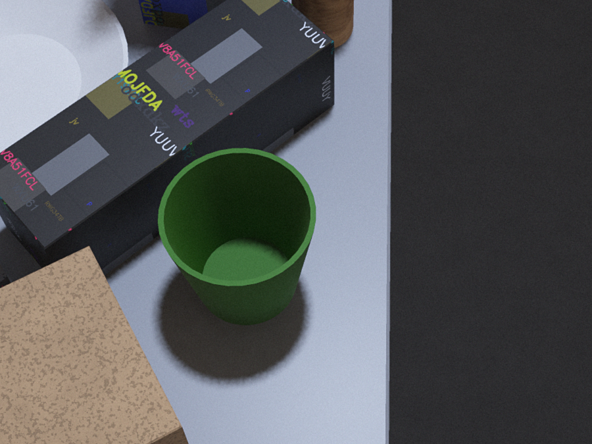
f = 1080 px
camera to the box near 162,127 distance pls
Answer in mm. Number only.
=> 609
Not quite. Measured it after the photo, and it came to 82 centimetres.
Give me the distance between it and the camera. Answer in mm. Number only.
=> 820
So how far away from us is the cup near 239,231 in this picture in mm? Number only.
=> 860
